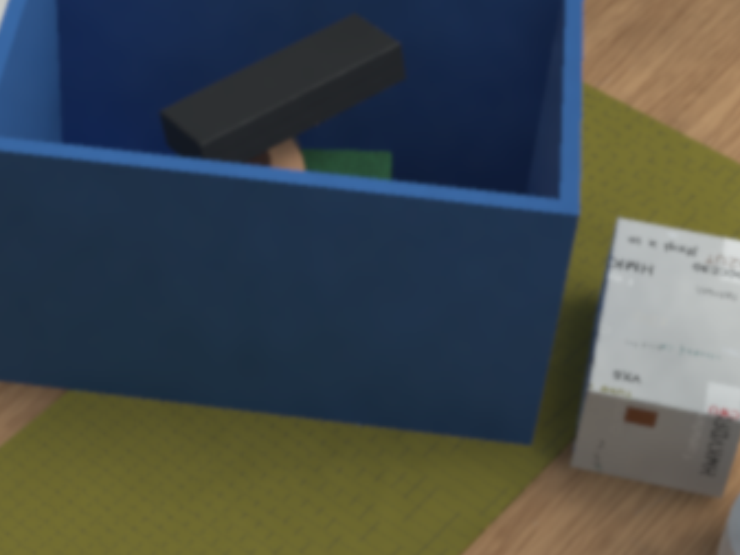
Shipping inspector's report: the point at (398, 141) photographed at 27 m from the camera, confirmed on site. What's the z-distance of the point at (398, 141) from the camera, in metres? About 1.205 m, going by the photo. Is 27 m a typo?
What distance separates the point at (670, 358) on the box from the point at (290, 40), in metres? 0.282 m
